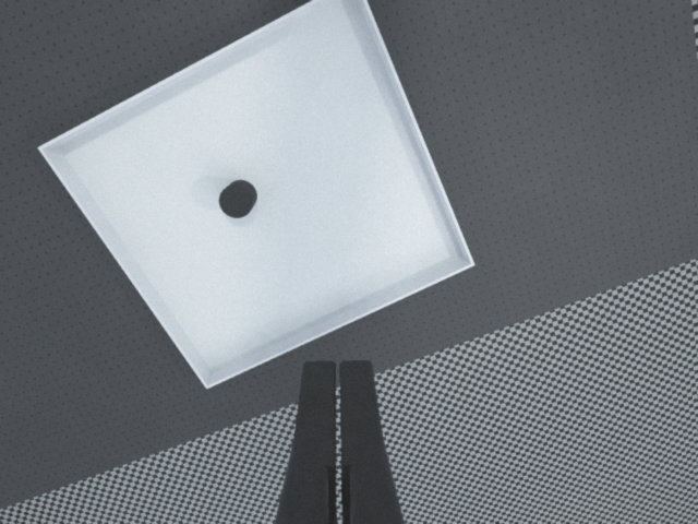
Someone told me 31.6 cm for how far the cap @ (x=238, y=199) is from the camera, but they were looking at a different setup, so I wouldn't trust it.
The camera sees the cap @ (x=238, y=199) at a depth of 35.2 cm.
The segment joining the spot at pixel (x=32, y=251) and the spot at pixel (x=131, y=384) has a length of 14.7 cm.
